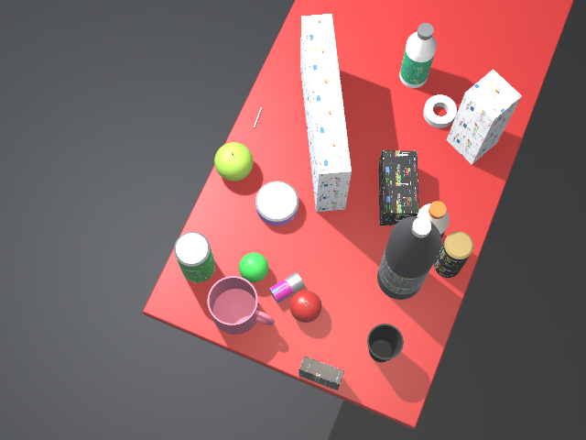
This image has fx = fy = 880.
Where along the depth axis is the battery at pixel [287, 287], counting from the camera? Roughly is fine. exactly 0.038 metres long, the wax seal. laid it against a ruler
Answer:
1.7 metres
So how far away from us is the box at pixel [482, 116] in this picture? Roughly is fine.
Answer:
1.6 metres
